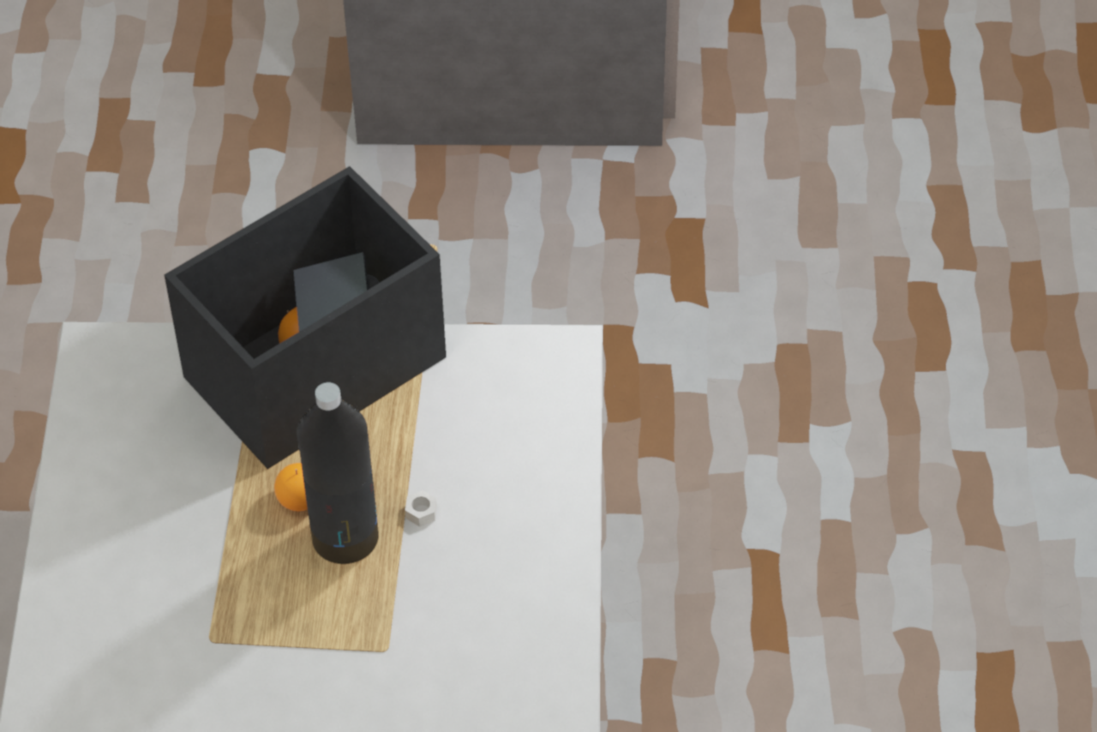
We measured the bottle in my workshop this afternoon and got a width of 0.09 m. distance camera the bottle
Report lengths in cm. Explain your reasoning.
Real size = 9.0 cm (given)
Edges: (303, 477), (371, 469)
Size in pixels = √((371 - 303)² + (477 - 469)²) = 68 px
Focal length ≈ 2770 px
Distance = focal length × real size / size in pixels = 2770 × 9.0 / 68 = 366.6 cm
